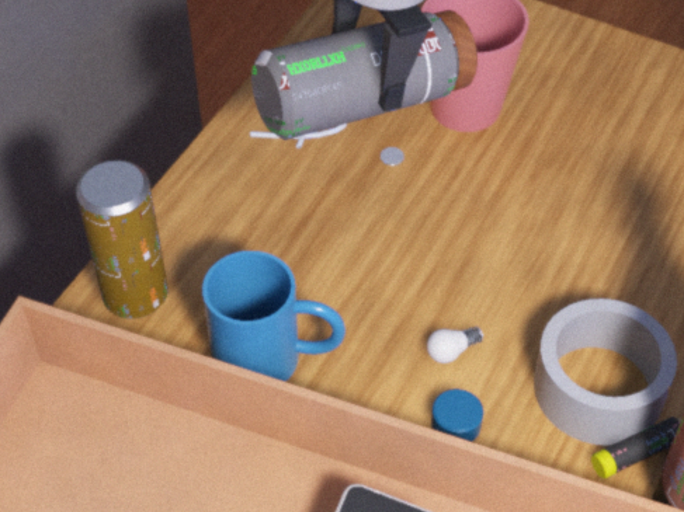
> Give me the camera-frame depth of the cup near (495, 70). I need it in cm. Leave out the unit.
106.9
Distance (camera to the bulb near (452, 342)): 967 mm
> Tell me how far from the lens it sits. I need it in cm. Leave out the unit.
96.7
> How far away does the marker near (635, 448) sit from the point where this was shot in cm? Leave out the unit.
91.7
